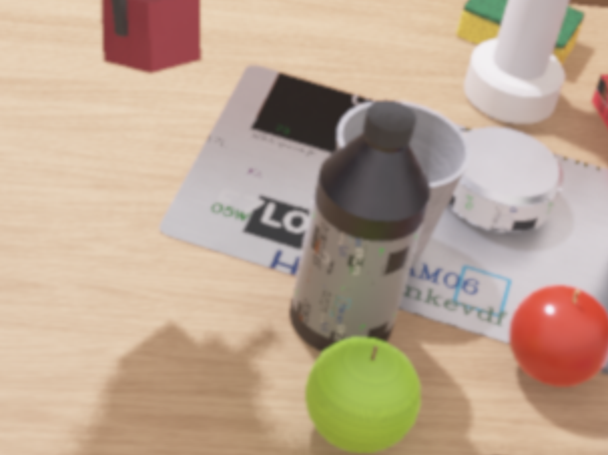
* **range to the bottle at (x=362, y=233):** 94.3cm
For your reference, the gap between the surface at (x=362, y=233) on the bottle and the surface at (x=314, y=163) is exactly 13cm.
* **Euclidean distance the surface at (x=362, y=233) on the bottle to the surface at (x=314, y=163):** 13cm
